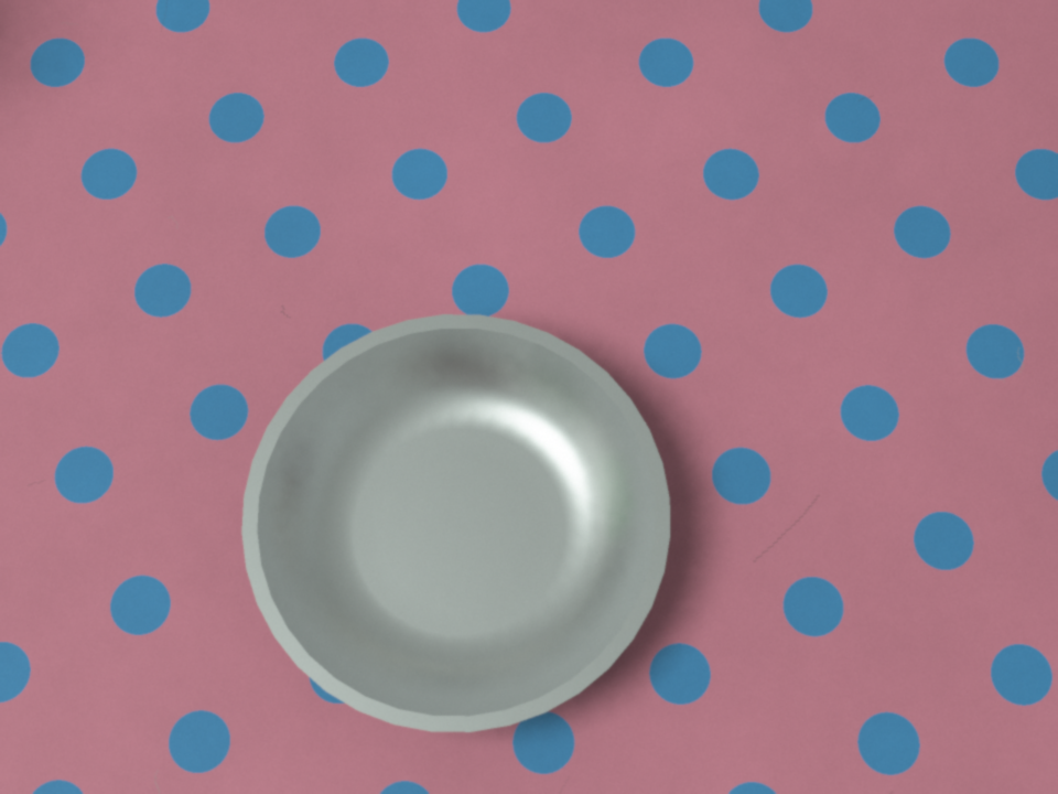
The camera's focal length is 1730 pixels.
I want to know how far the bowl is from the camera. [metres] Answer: 0.352 m.
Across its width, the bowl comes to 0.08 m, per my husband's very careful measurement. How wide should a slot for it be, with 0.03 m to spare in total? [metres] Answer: 0.11 m.
